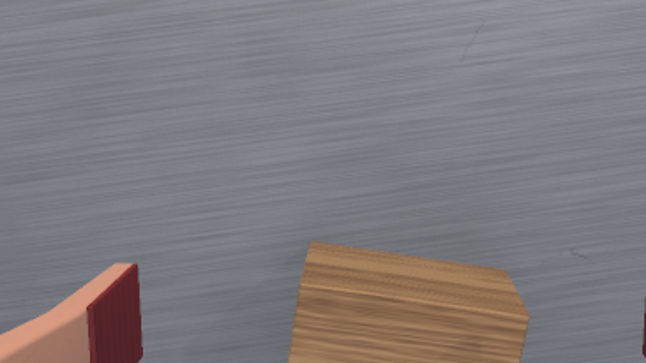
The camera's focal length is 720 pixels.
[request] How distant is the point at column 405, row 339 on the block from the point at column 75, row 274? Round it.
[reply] Around 10 centimetres
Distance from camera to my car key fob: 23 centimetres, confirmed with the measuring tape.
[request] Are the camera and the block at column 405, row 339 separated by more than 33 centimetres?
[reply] No
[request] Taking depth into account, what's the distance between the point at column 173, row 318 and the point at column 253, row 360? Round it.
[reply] Around 3 centimetres
